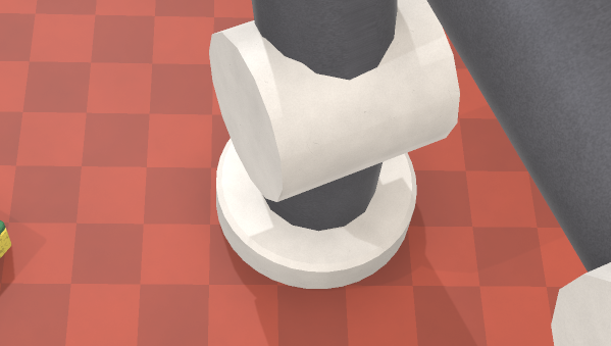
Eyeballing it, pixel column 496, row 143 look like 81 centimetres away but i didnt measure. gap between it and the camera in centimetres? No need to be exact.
83 centimetres
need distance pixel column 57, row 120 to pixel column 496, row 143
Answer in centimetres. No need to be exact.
33 centimetres
